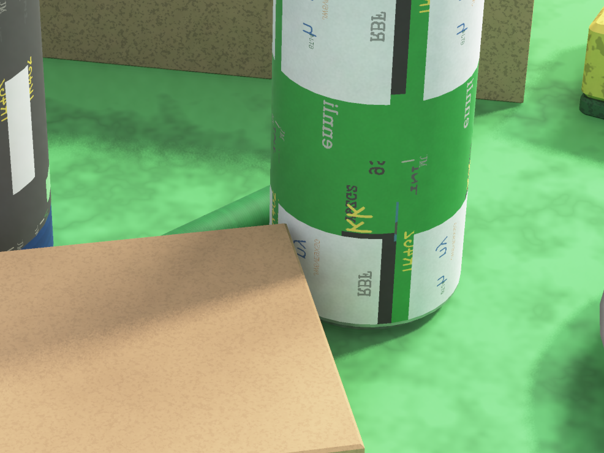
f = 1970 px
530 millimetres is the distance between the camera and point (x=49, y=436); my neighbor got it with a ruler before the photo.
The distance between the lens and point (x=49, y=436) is 530 millimetres.
